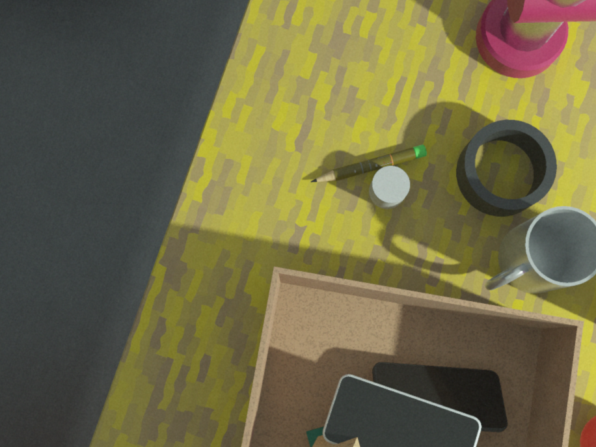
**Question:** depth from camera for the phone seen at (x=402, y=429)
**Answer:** approximately 32.6 in

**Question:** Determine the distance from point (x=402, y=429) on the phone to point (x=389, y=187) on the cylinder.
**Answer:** approximately 9.9 in

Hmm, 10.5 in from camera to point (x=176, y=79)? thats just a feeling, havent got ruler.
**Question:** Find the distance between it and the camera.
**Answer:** approximately 68.9 in

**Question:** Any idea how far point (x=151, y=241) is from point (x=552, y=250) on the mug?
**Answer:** approximately 38 in

